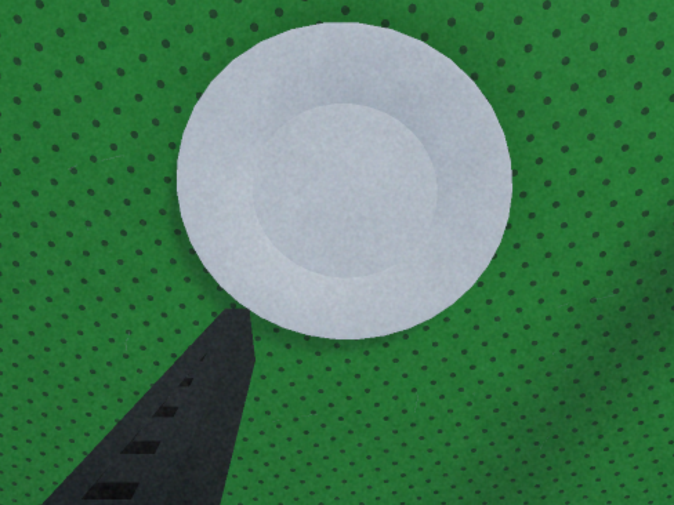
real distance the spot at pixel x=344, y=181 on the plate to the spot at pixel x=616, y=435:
34 cm
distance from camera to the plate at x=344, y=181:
33 cm
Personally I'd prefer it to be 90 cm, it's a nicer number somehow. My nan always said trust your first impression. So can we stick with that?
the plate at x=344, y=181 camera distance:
33 cm
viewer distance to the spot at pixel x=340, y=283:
36 cm
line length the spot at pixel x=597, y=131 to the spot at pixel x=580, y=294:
13 cm
